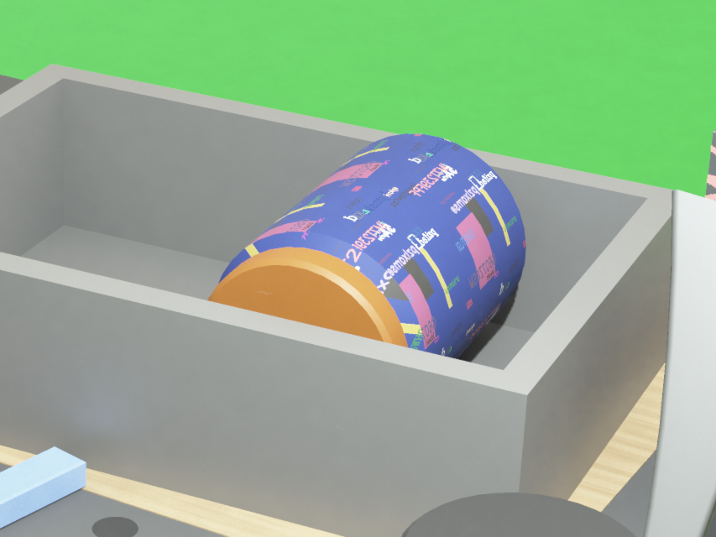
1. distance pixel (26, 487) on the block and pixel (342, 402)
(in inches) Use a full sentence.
Pixel (26, 487) on the block and pixel (342, 402) are 4.8 inches apart.
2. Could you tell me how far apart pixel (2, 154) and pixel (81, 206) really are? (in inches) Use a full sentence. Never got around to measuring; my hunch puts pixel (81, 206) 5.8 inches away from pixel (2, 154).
The Euclidean distance from pixel (2, 154) to pixel (81, 206) measures 2.7 inches.
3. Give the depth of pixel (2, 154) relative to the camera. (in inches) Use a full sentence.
Along the camera's viewing axis, pixel (2, 154) is 41.3 inches out.
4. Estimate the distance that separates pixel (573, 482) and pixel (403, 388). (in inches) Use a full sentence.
Between pixel (573, 482) and pixel (403, 388), the distance is 4 inches.
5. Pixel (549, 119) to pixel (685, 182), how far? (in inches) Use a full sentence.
Pixel (549, 119) and pixel (685, 182) are 11.3 inches apart.
